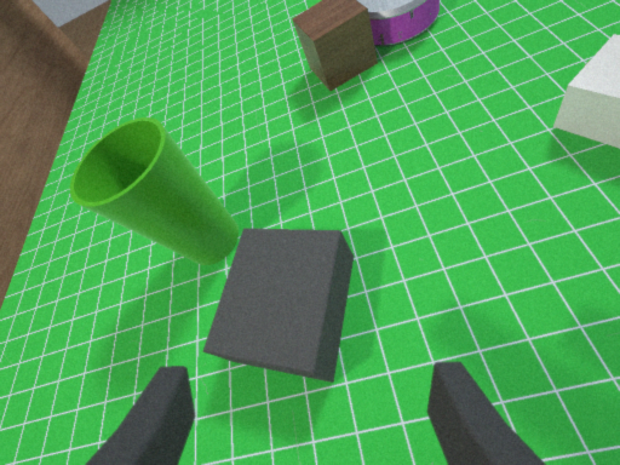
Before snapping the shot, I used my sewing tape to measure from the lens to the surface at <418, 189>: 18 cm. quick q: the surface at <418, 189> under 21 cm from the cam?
Yes.
